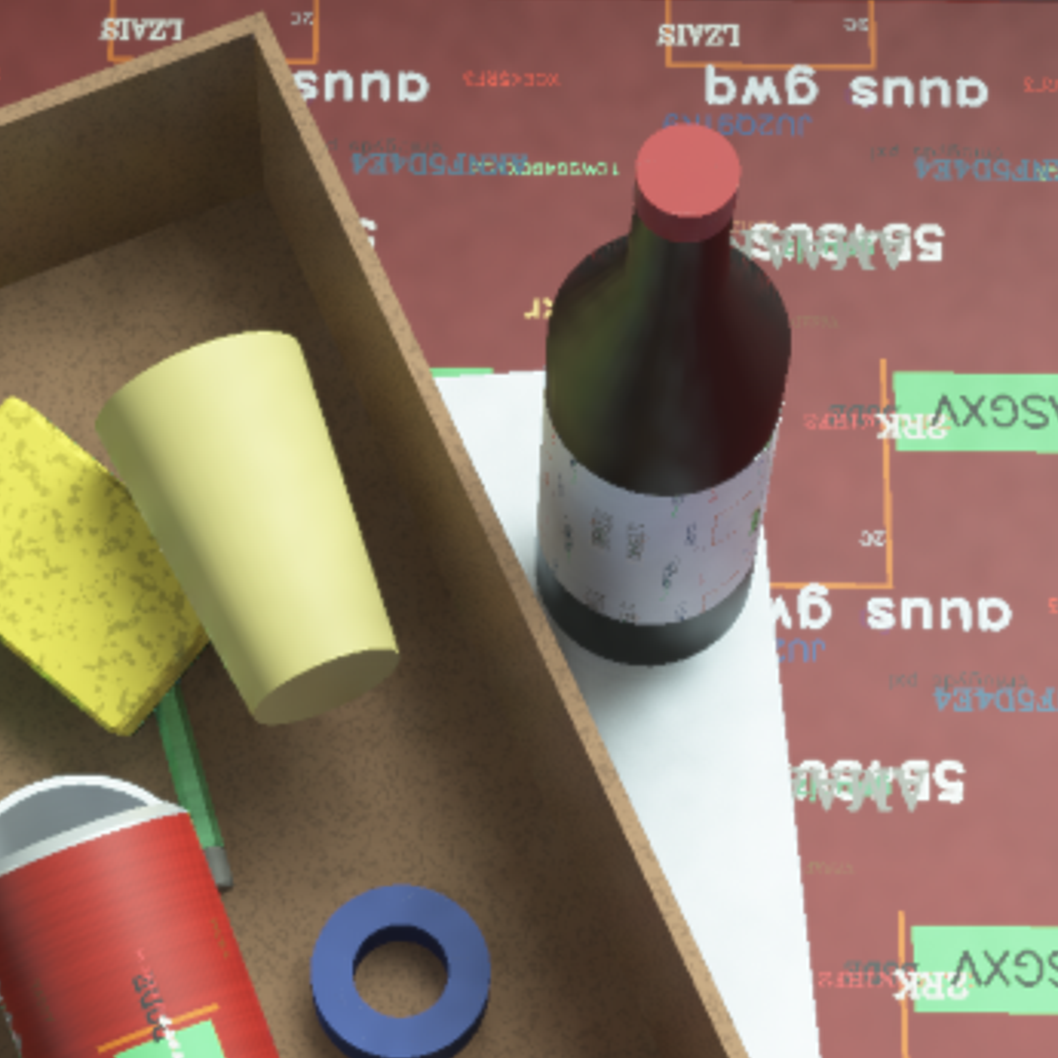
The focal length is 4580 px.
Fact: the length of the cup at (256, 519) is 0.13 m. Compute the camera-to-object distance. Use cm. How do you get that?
True size = 13.0 cm (from the question)
Opposite edges: (180, 353), (353, 699)
Apparent size = sqrt((353 - 180)**2 + (699 - 353)**2) = 387 px
Distance = focal length * true size / apparent size = 4580 * 13.0 / 387 = 153.9 cm
